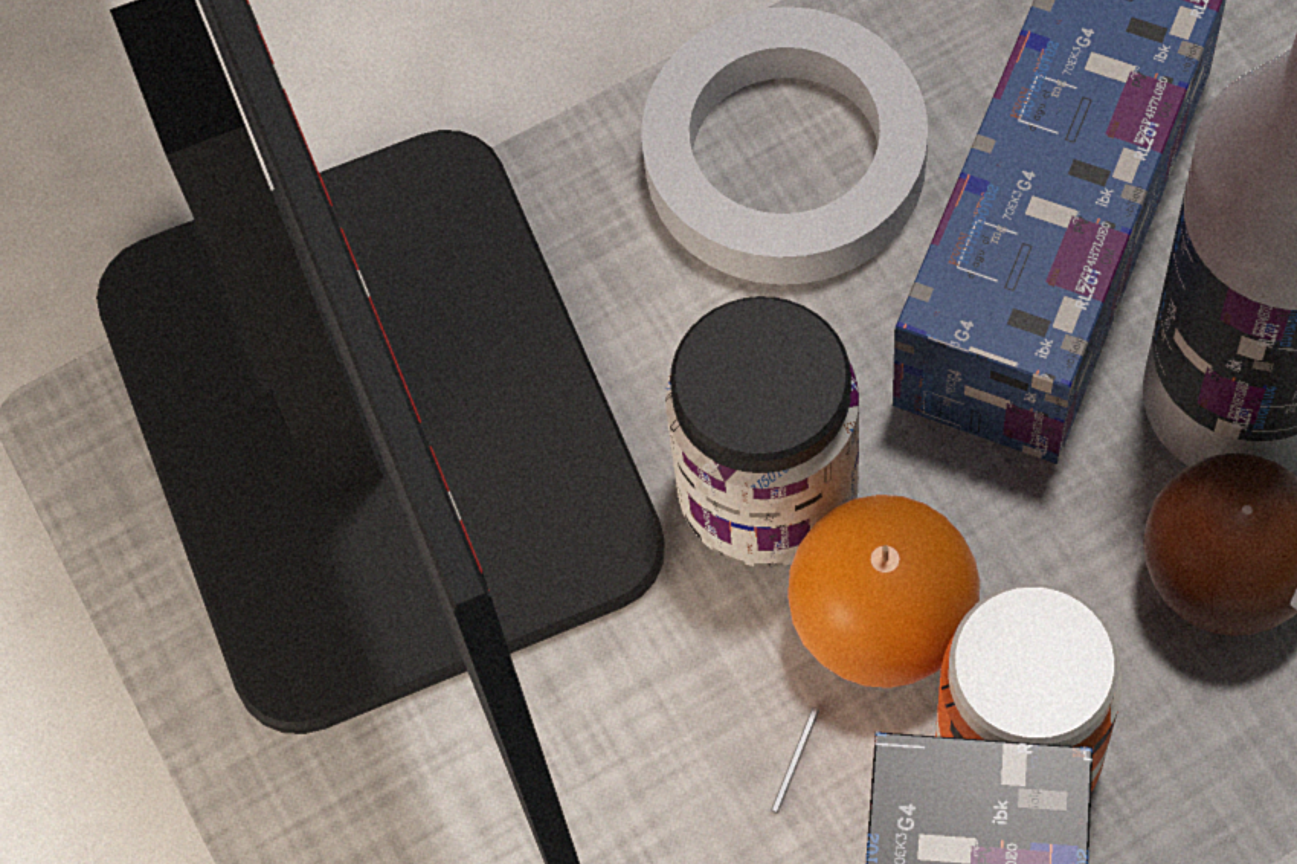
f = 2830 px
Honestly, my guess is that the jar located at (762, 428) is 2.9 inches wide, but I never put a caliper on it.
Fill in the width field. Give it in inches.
roughly 2.6 inches

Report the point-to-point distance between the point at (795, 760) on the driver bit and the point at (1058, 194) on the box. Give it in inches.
roughly 9.1 inches

